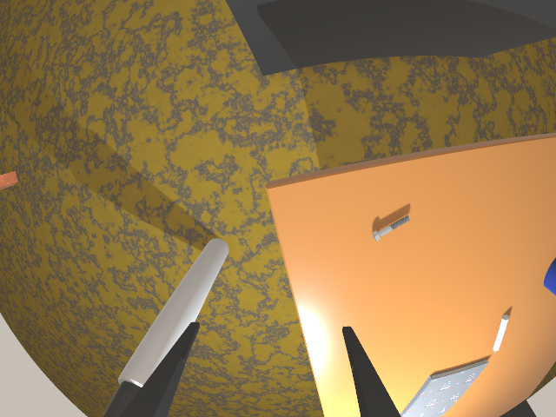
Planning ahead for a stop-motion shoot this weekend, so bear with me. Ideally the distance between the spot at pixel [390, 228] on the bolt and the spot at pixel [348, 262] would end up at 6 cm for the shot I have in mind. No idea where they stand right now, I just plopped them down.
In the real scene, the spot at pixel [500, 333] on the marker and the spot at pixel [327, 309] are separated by 34 cm, point to point.
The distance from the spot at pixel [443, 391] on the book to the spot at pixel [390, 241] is 39 cm.
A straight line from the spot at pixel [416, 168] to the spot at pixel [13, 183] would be 193 cm long.
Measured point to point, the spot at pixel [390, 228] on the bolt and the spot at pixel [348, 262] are 5 cm apart.
